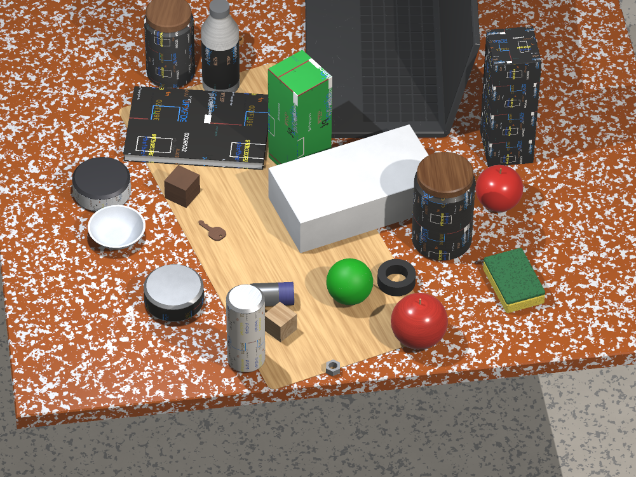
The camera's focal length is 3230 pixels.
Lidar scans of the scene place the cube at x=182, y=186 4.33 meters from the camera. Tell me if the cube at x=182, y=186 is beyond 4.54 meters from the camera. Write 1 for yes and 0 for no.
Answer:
0
